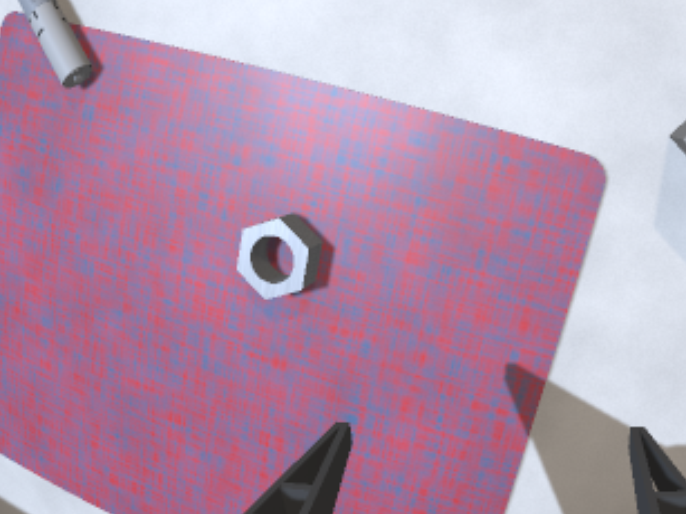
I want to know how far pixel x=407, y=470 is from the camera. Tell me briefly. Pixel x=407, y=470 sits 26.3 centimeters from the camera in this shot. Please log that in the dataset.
Depth: 26.3 centimeters.
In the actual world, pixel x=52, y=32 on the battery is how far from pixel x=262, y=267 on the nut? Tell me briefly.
12.8 centimeters
